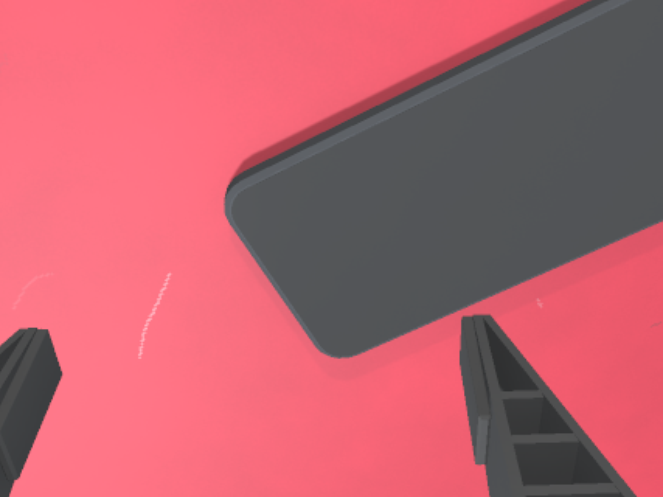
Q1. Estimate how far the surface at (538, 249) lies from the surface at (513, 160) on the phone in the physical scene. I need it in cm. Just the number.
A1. 3.1

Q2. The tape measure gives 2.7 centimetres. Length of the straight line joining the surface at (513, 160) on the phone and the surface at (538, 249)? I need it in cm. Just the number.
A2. 2.7

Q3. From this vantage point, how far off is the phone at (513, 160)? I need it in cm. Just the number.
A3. 19.5

